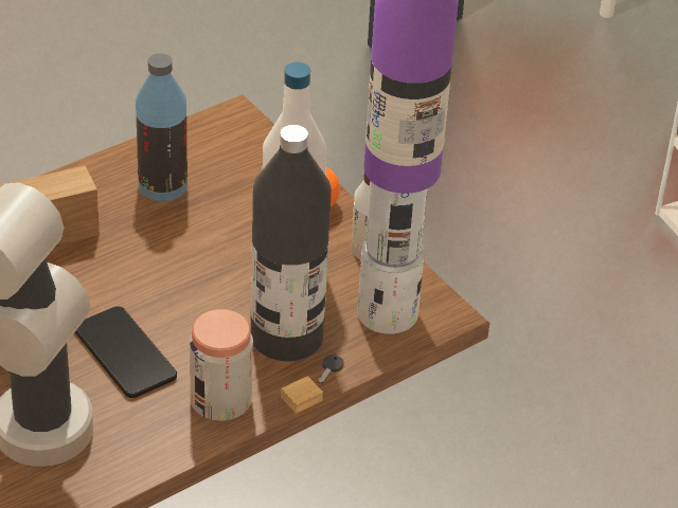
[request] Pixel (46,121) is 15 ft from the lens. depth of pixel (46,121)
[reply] You said it's 15 ft.
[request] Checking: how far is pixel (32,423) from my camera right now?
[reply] It's 8.8 ft away.
